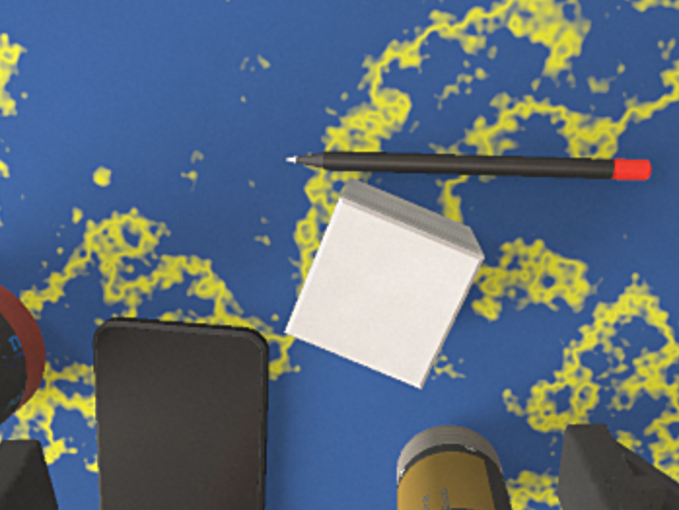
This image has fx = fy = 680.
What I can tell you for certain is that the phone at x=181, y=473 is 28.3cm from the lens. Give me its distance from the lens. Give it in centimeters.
28.3cm.

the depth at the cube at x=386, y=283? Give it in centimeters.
21.3cm.

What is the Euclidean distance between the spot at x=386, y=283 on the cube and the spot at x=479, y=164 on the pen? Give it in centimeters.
6.2cm.

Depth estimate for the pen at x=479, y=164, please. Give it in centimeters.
24.3cm.

